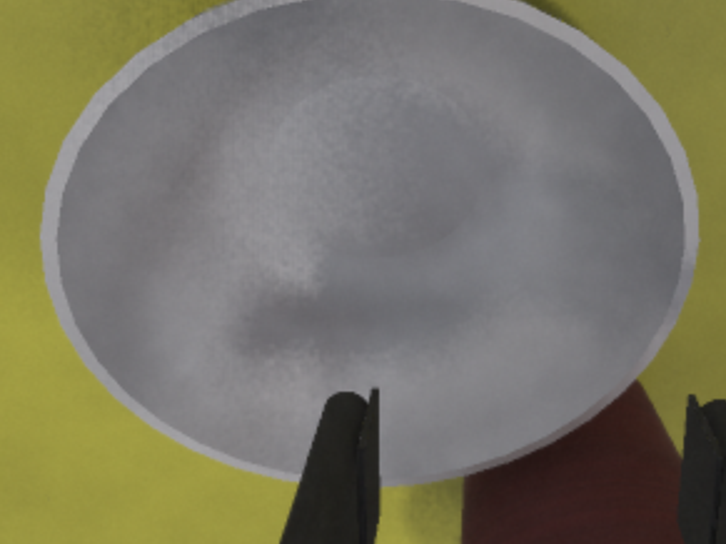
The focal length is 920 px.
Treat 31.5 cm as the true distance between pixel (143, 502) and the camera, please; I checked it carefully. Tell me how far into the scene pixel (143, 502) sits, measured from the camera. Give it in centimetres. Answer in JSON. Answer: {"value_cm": 31.5}
